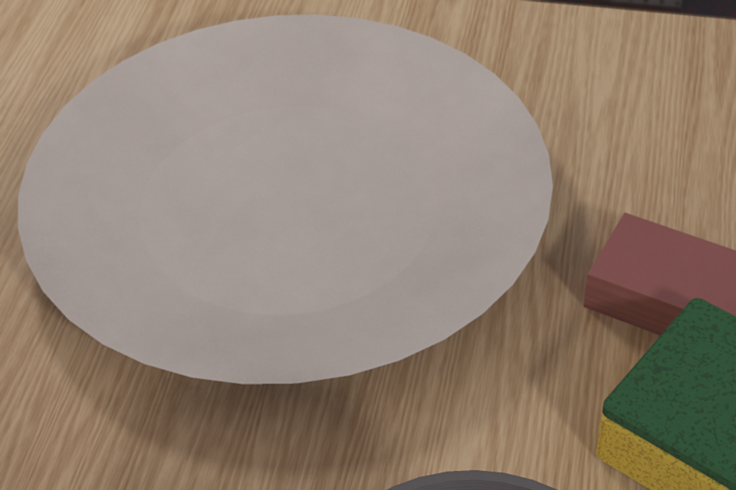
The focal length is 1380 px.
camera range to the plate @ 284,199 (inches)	21.6
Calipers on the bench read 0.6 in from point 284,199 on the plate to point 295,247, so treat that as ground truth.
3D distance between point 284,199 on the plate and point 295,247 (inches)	0.6
